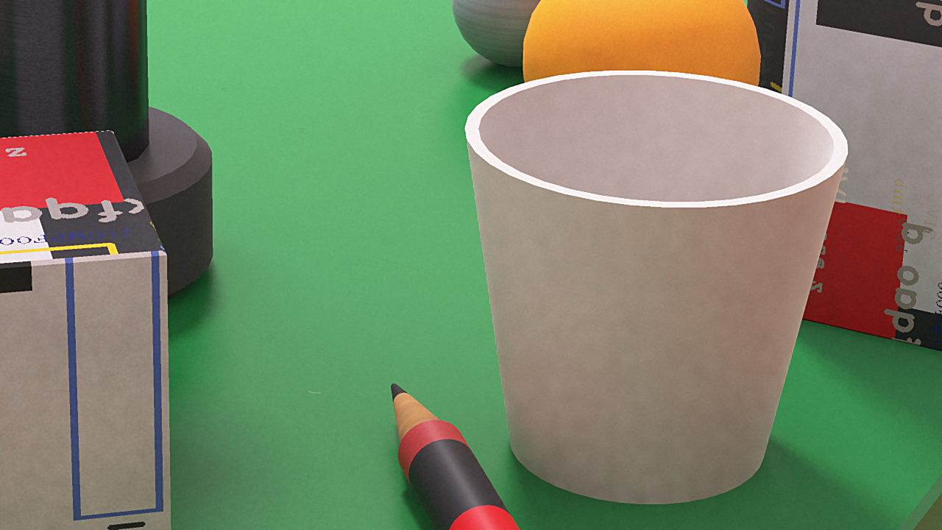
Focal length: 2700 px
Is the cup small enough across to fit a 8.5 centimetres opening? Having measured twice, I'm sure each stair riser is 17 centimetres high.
yes
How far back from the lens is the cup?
57.5 centimetres
